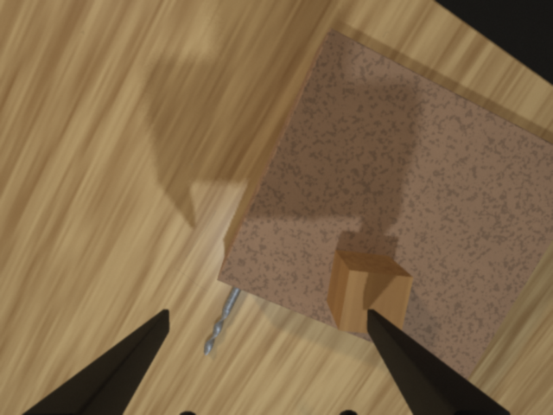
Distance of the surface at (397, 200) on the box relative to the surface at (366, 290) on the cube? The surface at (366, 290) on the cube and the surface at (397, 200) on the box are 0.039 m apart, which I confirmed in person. 0.039 m.
